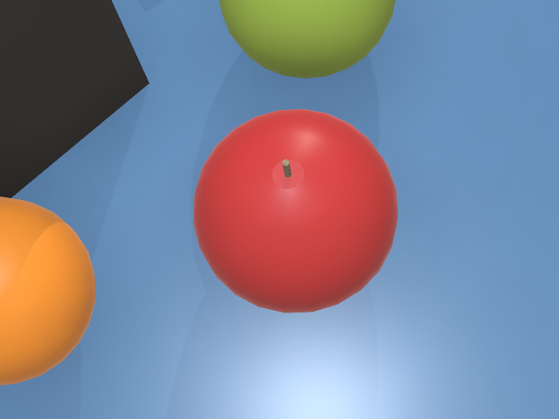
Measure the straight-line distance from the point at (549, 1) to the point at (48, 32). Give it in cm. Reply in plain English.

Between the point at (549, 1) and the point at (48, 32), the distance is 23.1 centimetres.

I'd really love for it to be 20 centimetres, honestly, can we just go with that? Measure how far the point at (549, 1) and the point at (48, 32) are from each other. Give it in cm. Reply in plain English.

The straight-line distance between the point at (549, 1) and the point at (48, 32) is 23.1 centimetres.

